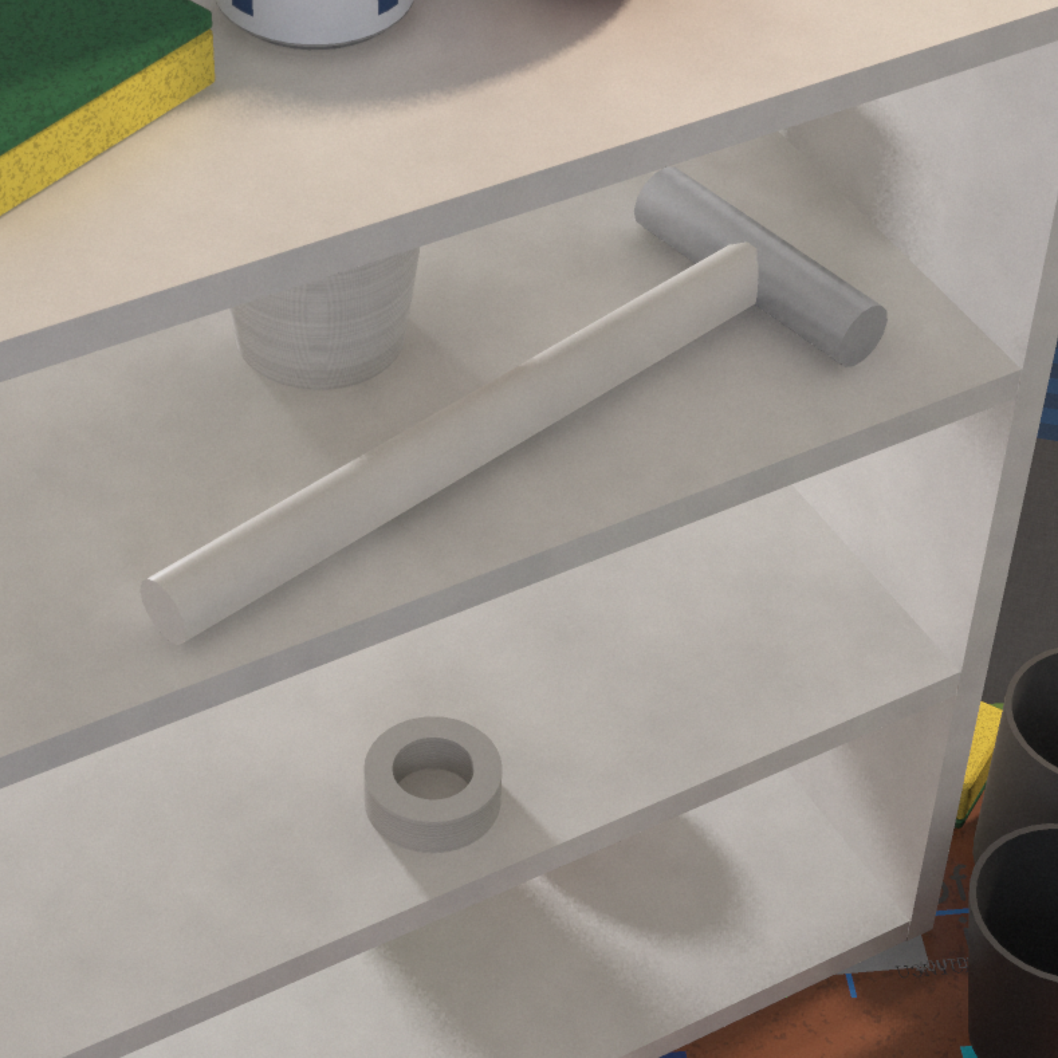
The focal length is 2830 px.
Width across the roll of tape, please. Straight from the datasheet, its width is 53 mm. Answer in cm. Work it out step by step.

Physical size = 5.3 cm (as stated)
Answer: 5.3 cm
